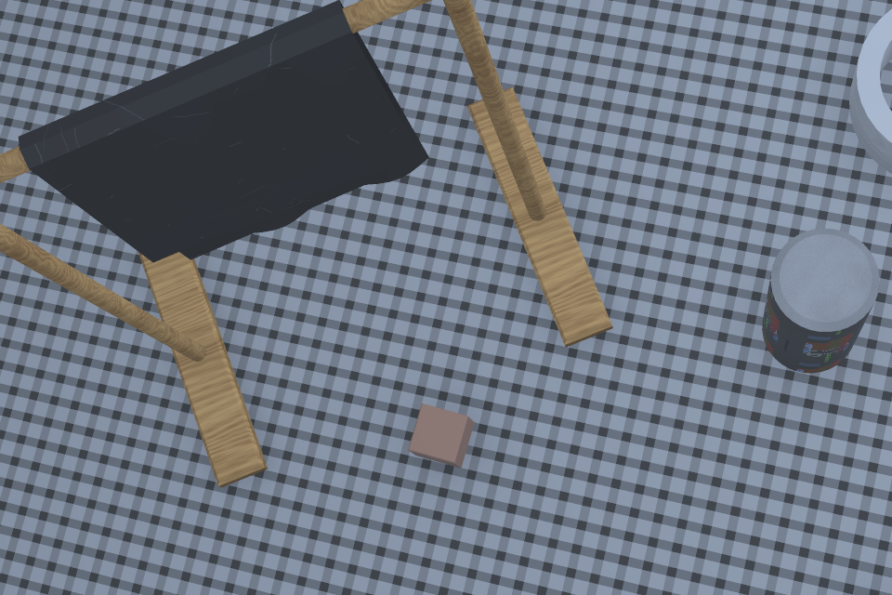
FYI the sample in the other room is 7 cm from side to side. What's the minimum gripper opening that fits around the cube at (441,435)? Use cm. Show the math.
Depth ≈ 93.1 cm
Opposite edges: (415, 428), (468, 443)
Size in the image = √((468 − 415)² + (443 − 428)²) = 55 px
Focal length ≈ 1620 px
Actual size = depth × size in the image / focal length = 93.1 × 55 / 1620 = 3.2 cm
